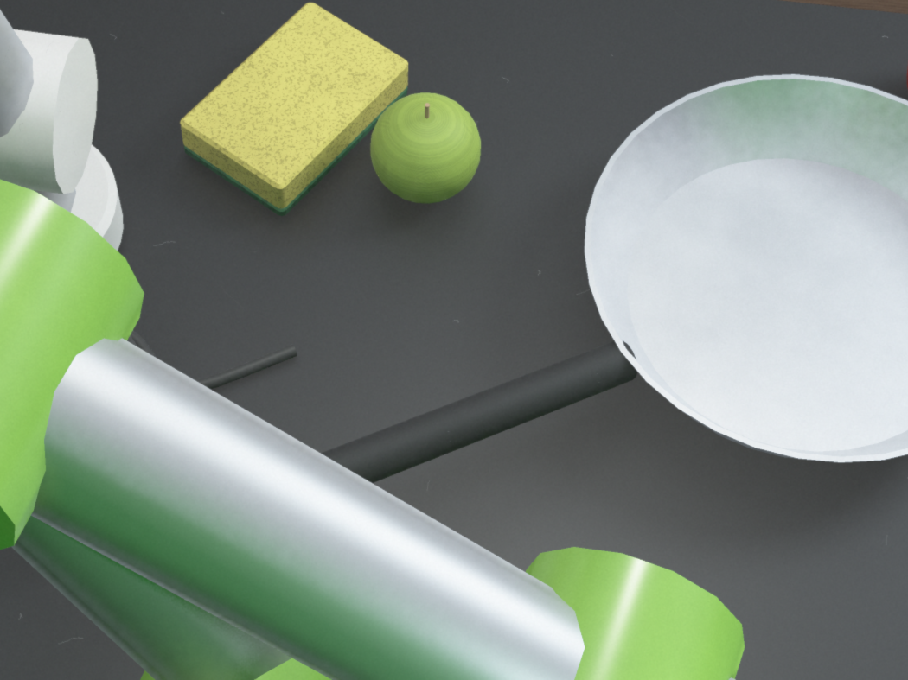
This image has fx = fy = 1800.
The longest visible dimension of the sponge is 11.7 centimeters.
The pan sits 97.3 centimeters from the camera.
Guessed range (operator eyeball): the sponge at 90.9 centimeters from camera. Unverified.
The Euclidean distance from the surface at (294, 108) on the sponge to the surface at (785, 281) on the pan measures 28.5 centimeters.
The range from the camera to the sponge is 99.5 centimeters.
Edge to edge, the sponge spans 7.9 centimeters.
